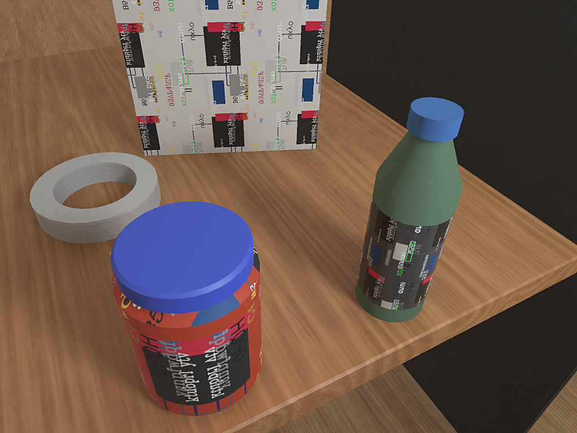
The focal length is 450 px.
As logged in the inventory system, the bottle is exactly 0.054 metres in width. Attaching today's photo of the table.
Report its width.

The physical width of the bottle comes out to 0.054 metres.

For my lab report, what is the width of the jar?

The jar has a width of 0.078 metres.

